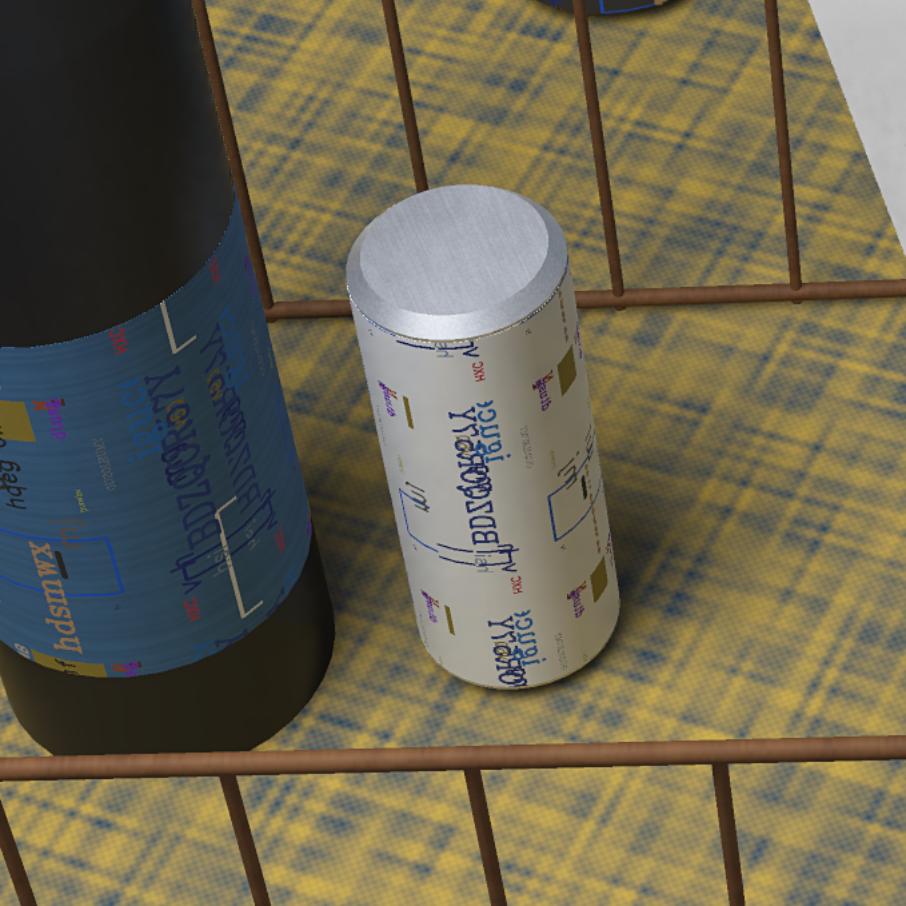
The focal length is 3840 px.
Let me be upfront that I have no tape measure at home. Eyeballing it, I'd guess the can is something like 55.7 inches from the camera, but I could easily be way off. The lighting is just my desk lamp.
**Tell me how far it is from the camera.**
36.1 inches

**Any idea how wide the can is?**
2 inches

